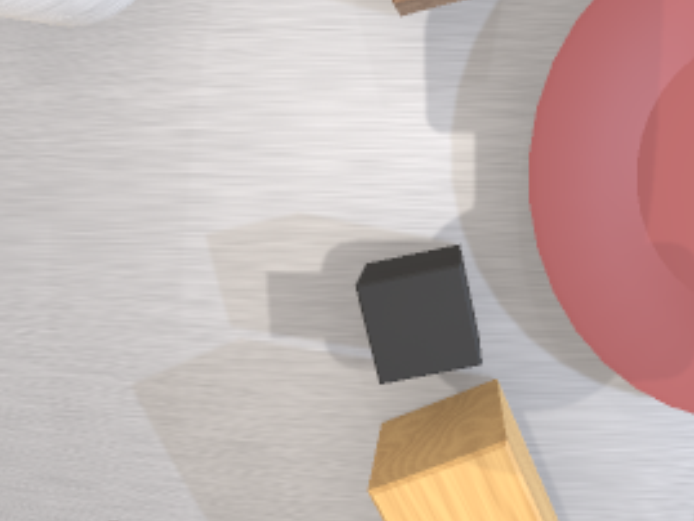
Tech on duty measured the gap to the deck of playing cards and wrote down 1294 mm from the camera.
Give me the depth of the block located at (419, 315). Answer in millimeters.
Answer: 241 mm
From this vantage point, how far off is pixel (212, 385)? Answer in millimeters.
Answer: 294 mm
